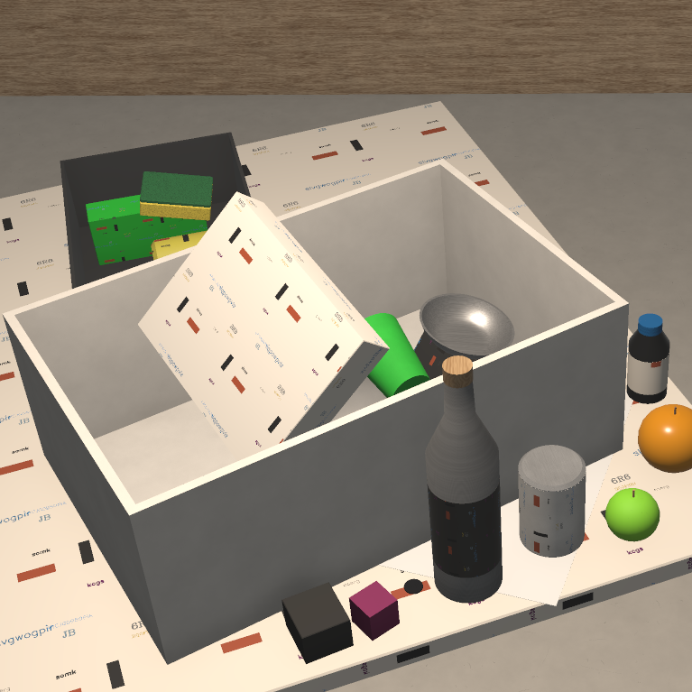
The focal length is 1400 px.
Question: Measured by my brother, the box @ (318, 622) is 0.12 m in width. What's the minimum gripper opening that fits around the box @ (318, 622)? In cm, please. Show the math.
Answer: Actual span ≈ 12.0 cm (your figure)
Answer: 12.0 cm
